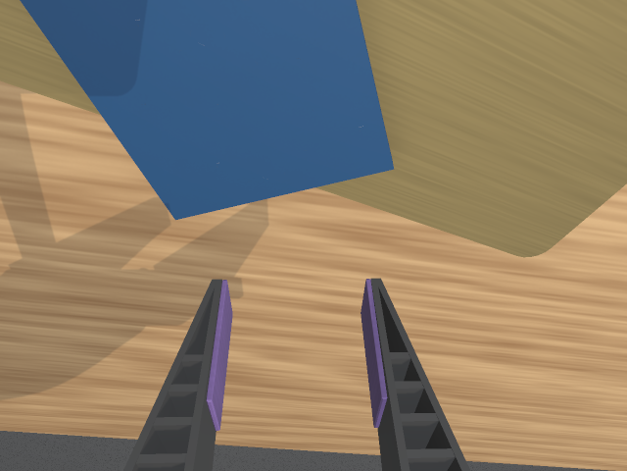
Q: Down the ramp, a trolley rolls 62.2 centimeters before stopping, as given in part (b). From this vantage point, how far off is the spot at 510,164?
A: 18.3 centimeters
